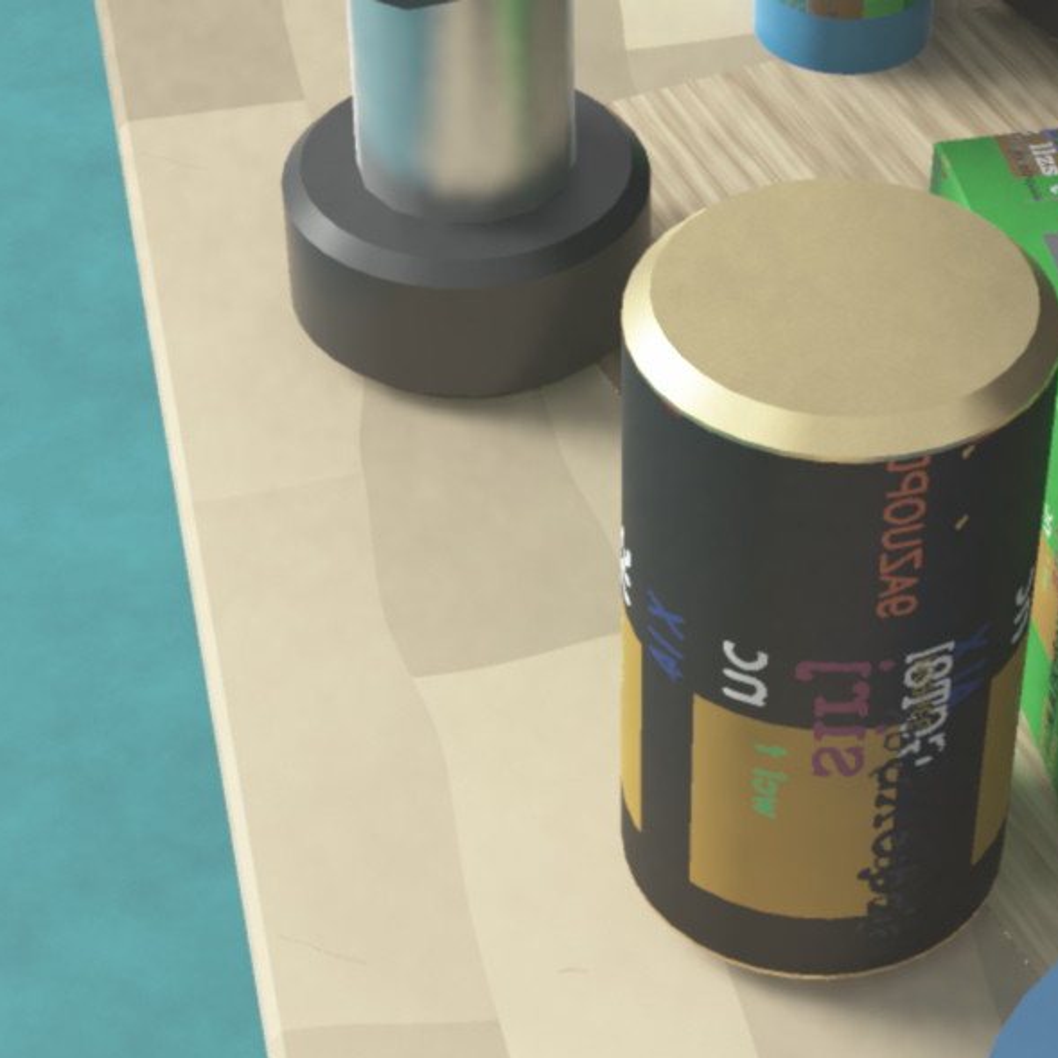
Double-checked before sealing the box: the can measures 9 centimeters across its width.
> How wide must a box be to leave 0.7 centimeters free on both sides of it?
That comes to 10.4 centimeters.
